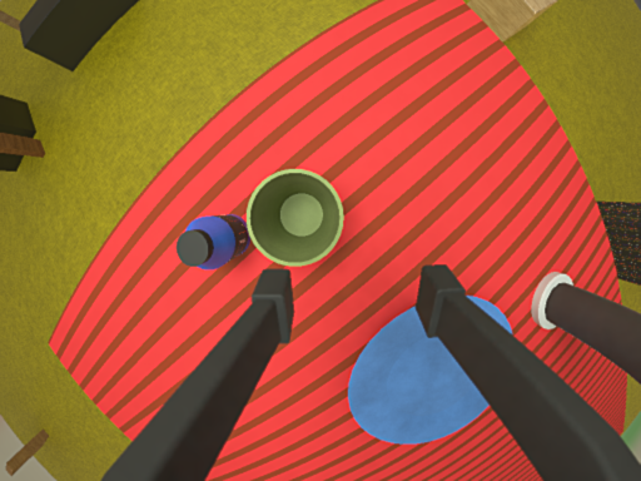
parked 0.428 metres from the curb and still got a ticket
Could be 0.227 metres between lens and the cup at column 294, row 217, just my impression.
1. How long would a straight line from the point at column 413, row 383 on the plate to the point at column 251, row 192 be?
0.331 metres.
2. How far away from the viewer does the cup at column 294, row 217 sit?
0.31 metres.
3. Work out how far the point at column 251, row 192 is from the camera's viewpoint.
0.31 metres.
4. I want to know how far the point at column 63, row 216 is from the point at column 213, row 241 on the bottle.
1.429 metres.
